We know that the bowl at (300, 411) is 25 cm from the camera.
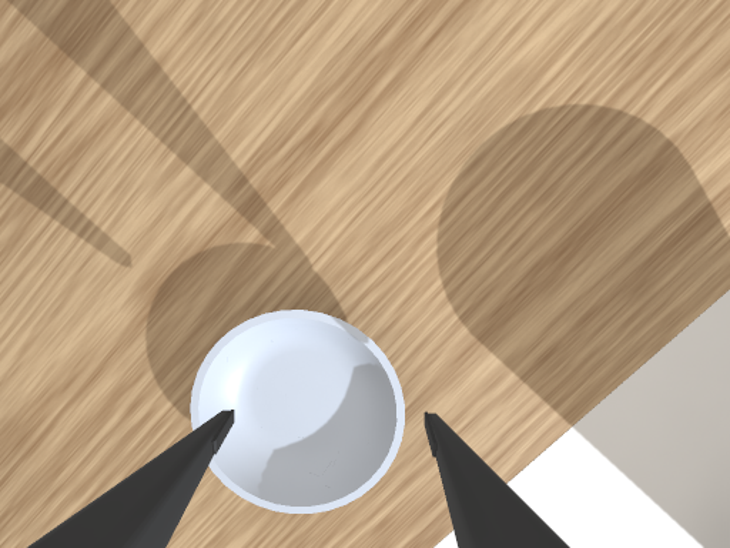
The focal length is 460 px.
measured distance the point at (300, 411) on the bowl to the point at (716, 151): 25.1 cm
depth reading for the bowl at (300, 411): 25 cm
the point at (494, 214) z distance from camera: 23.9 cm
